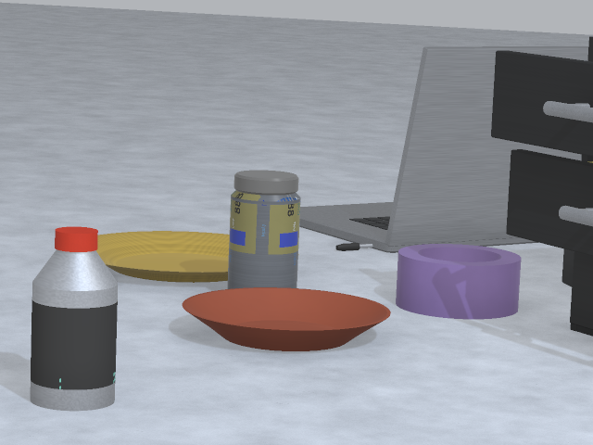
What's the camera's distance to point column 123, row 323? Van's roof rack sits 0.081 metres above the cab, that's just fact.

Around 1.65 metres

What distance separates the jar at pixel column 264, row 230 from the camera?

Around 1.73 metres

